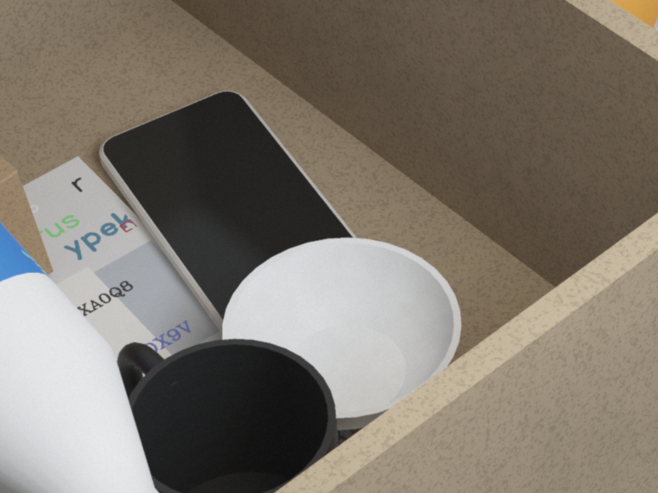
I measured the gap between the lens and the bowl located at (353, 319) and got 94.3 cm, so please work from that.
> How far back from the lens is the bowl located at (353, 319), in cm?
94.3 cm
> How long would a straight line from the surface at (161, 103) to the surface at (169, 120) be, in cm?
approximately 2.1 cm
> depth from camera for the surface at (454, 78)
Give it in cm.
approximately 93.6 cm
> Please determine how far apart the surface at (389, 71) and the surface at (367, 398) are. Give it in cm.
approximately 13.9 cm
